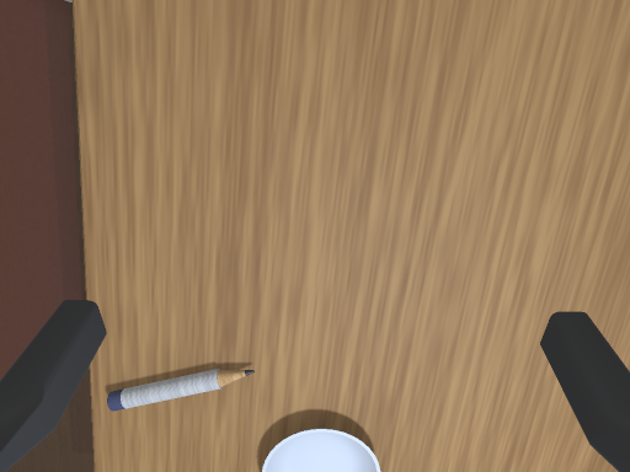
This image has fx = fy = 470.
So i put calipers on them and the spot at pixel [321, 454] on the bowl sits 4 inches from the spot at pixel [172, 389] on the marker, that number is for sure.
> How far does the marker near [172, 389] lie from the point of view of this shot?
approximately 10.7 inches
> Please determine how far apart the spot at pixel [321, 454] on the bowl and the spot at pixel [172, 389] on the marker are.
4 inches
